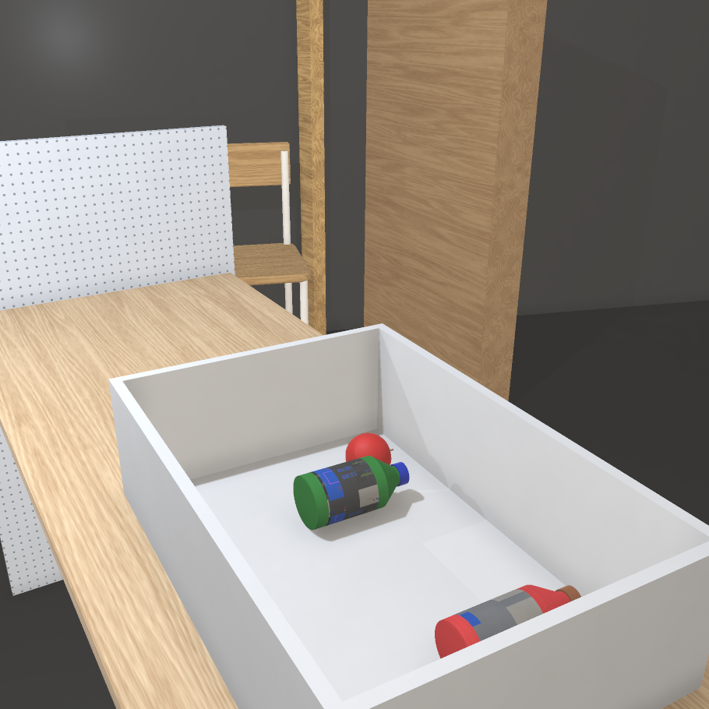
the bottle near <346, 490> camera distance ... 97.1 cm
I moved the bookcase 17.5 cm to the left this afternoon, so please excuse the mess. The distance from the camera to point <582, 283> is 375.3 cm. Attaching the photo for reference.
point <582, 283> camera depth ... 375.3 cm
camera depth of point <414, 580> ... 90.2 cm
